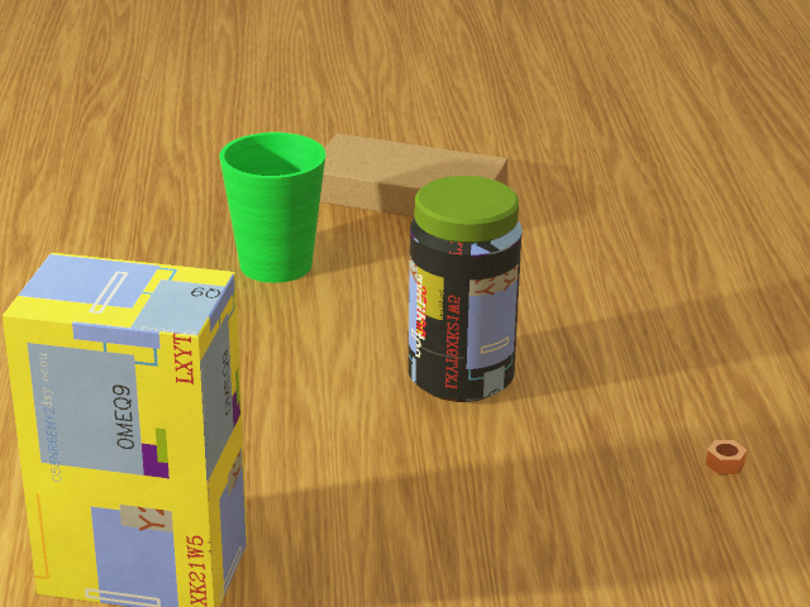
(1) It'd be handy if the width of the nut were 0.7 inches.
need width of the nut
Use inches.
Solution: 0.8 inches
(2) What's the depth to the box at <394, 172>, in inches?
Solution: 48.5 inches
